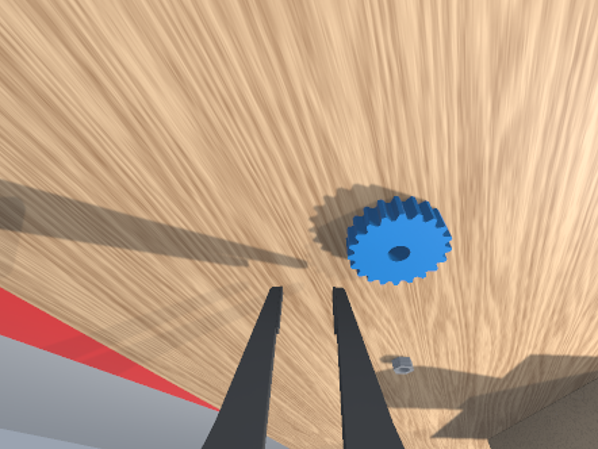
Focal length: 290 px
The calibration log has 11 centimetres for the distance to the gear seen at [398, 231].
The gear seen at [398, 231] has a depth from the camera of 11 centimetres.
